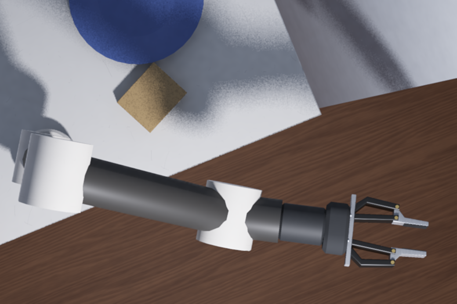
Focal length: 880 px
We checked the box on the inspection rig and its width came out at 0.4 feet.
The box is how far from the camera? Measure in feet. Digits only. 6.5
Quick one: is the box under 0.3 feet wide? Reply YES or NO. NO.
